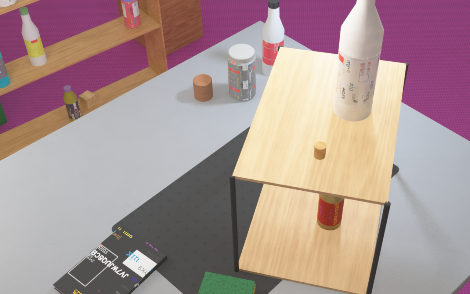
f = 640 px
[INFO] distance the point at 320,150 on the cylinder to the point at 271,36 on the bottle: 65 cm
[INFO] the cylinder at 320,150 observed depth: 115 cm
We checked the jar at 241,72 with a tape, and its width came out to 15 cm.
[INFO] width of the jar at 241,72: 15 cm
